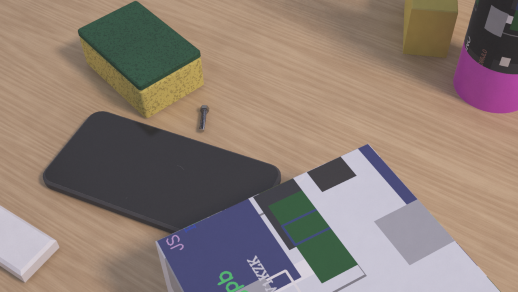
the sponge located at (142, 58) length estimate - 9.4 centimetres
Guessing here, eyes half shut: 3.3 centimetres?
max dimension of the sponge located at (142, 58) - 9.4 centimetres
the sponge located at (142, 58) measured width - 6.5 centimetres
